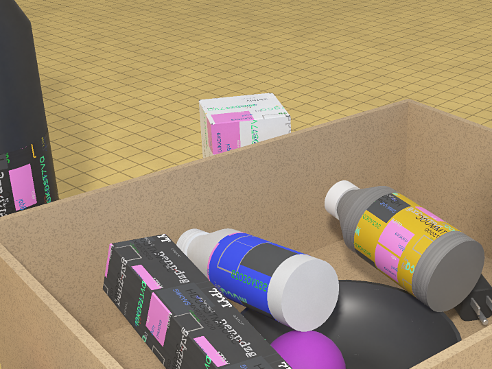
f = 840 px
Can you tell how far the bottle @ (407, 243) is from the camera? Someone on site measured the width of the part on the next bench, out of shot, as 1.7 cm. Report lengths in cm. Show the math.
Real size: about 5.5 cm
Endpoints: (379, 271), (422, 207)
Size in the image = sqrt((422 - 379)^2 + (271 - 207)^2) = 77 px
Distance from the camera = focal length * real size / size in the image = 840 * 5.5 / 77 = 60.0 cm
